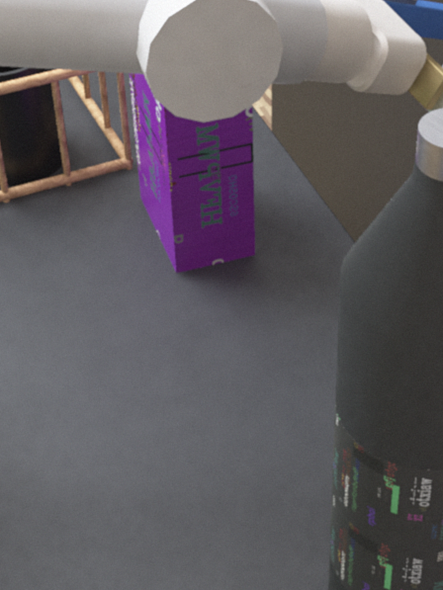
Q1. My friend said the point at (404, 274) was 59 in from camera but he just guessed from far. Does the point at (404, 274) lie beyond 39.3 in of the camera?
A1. No.

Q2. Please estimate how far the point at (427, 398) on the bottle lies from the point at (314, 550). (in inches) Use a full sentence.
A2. A string stretched from the point at (427, 398) on the bottle to the point at (314, 550) would measure 8.6 in.

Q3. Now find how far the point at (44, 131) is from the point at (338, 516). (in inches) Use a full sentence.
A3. Measured point to point, the point at (338, 516) and the point at (44, 131) are 18.6 in apart.

